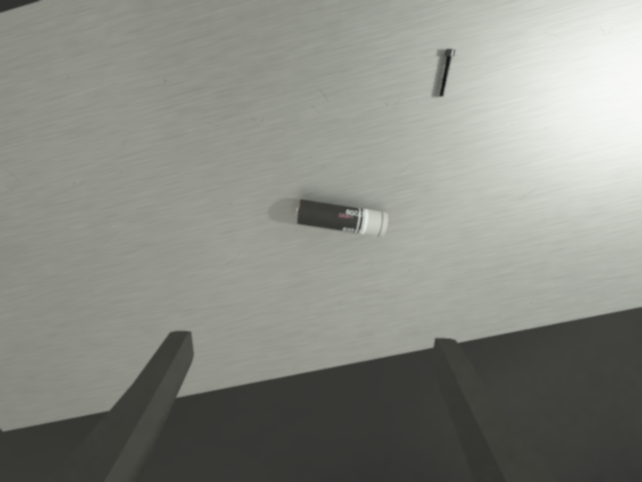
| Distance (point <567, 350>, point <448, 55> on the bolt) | 0.213 m |
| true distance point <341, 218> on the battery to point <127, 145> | 0.123 m |
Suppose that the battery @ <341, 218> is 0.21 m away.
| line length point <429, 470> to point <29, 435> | 0.321 m |
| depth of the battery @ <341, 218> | 0.21 m |
